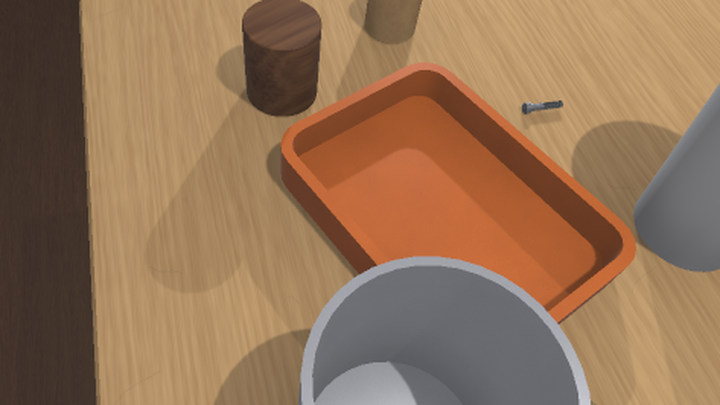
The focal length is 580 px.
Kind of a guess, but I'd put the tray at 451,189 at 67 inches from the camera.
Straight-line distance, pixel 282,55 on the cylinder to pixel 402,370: 6.1 inches.
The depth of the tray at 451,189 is 11.7 inches.
